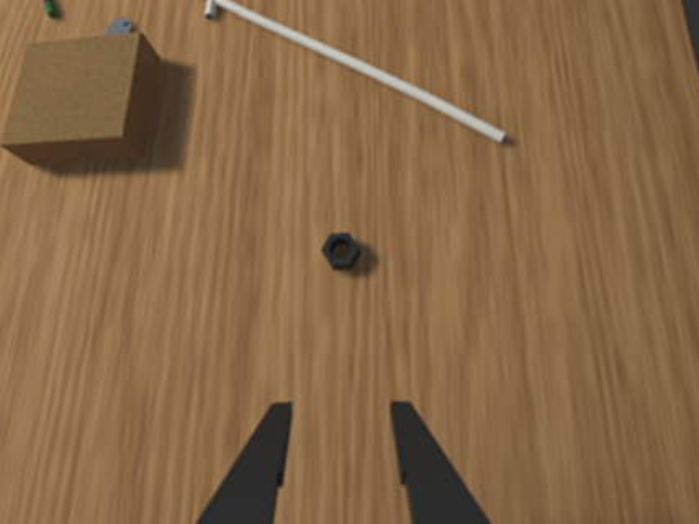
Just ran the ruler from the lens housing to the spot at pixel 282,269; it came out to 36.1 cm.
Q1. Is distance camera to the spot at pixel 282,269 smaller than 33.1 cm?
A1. no

